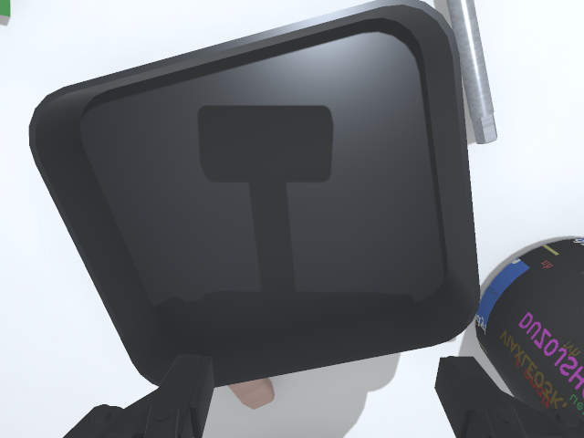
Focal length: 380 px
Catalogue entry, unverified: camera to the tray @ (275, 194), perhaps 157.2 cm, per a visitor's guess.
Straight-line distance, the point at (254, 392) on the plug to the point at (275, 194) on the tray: 9.9 cm.
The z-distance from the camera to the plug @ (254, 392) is 18.6 cm.
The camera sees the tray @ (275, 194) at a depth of 15.7 cm.
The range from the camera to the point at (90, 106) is 14.6 cm.
